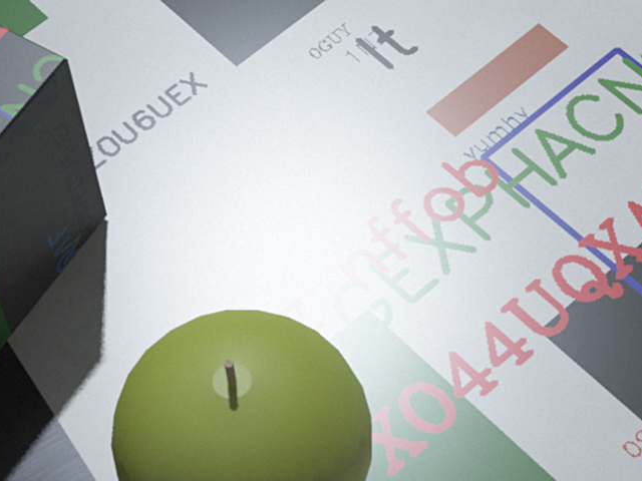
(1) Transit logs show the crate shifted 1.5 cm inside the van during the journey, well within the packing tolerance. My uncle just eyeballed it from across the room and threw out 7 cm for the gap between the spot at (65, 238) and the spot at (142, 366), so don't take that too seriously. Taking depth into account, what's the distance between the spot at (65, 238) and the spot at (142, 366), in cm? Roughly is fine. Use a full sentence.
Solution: The segment joining the spot at (65, 238) and the spot at (142, 366) has a length of 9 cm.
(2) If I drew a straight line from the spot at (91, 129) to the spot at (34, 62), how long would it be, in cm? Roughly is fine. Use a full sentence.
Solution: Taking depth into account, the spot at (91, 129) and the spot at (34, 62) are 9 cm apart.
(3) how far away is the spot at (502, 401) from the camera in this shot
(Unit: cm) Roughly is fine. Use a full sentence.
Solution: The camera sees the spot at (502, 401) at a depth of 63 cm.
